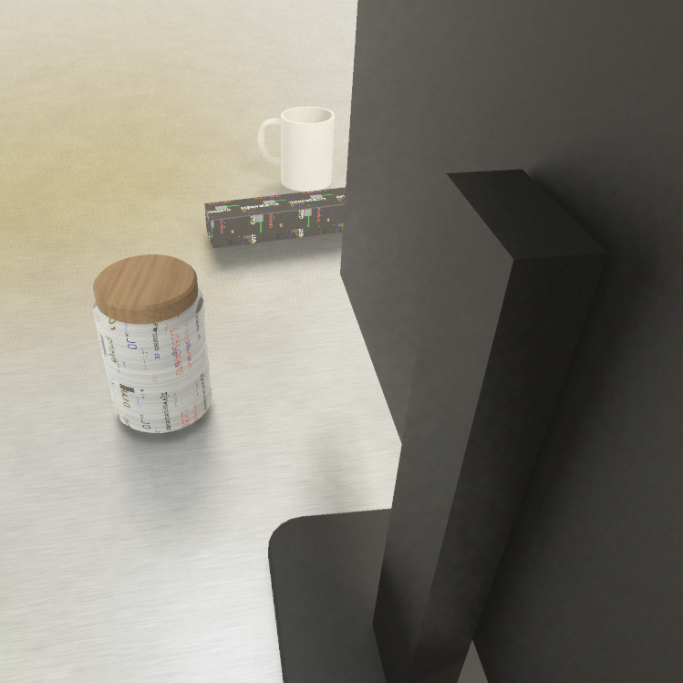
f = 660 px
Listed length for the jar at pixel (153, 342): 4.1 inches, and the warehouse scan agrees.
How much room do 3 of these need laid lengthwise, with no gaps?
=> That would be 12.3 inches.
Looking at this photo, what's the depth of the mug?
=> The camera is 25.3 inches from the mug.
